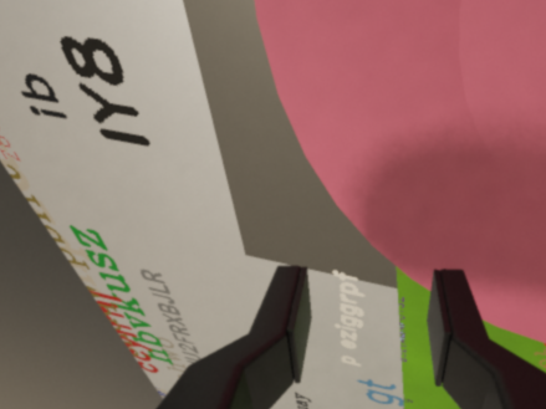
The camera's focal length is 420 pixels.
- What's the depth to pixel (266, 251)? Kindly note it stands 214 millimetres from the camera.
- 214 millimetres
